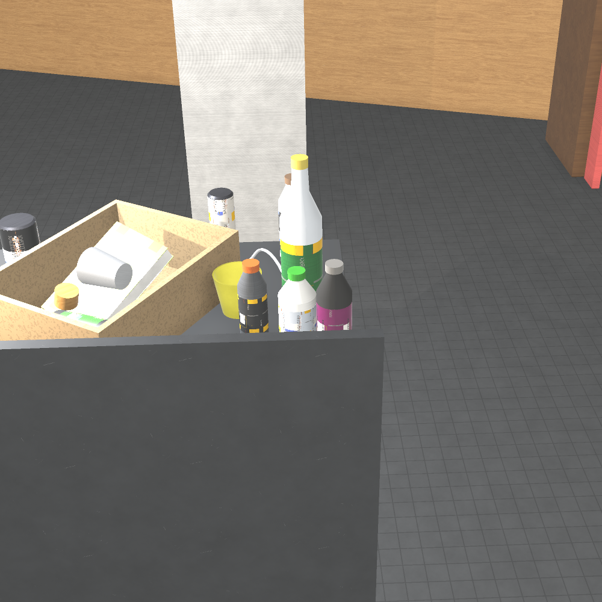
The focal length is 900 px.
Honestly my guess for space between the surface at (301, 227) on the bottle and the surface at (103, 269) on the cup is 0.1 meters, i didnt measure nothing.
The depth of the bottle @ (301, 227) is 1.6 meters.
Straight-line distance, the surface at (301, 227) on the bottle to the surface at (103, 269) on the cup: 0.4 meters.
